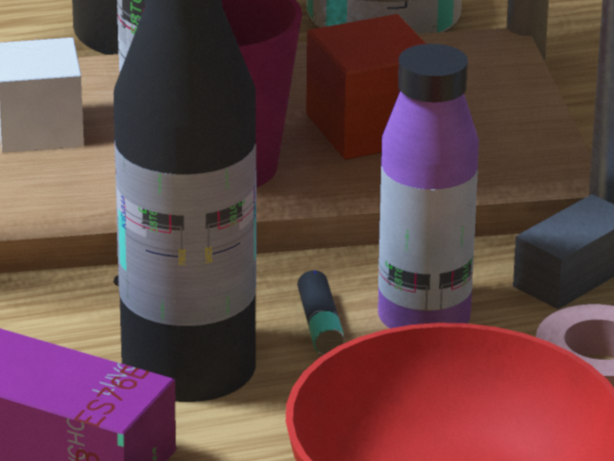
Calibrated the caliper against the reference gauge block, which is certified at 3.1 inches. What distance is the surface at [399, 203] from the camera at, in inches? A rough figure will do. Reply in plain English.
Maybe 48 inches.
